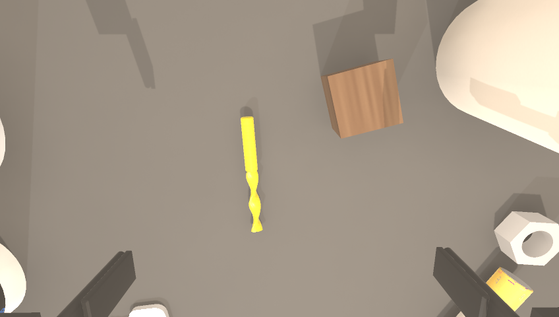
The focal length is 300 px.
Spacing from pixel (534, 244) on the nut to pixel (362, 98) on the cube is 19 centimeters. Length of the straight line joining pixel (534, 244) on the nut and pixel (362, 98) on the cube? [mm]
190 mm
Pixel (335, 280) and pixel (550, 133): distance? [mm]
approx. 187 mm
